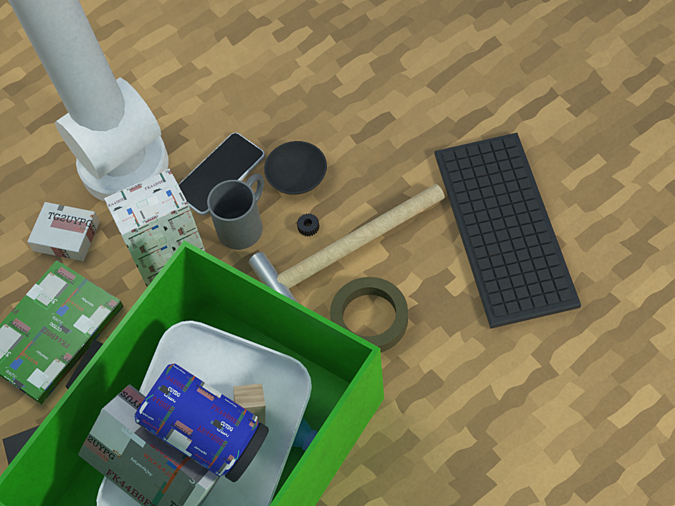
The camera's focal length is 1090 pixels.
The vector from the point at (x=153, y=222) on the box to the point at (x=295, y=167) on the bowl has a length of 0.29 metres.
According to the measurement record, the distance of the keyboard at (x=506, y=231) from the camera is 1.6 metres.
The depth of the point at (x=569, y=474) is 1.44 metres.
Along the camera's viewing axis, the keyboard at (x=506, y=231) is 1.6 metres out.
